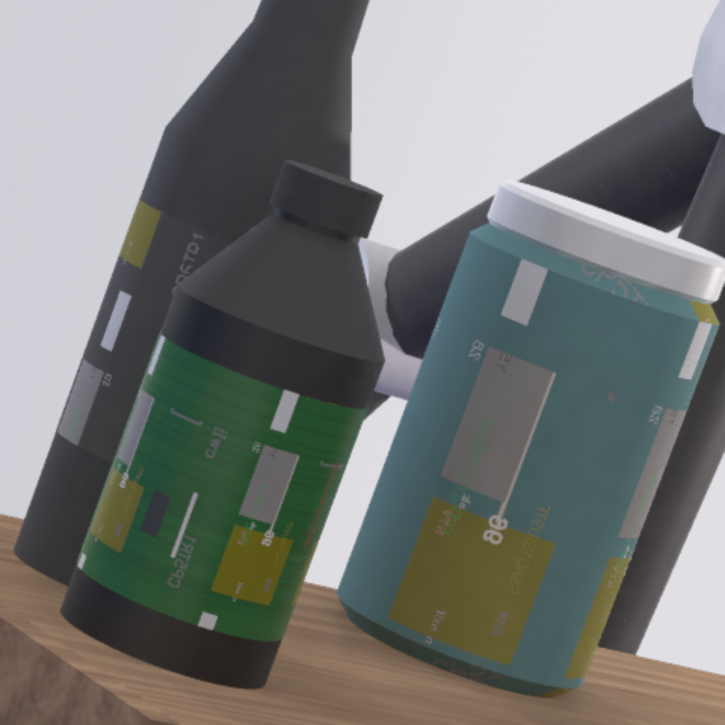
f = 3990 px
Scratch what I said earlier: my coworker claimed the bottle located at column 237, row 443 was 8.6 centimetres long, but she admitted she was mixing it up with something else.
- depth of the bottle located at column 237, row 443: 111.9 centimetres
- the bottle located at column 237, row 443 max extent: 14.7 centimetres
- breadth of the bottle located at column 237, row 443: 6.2 centimetres
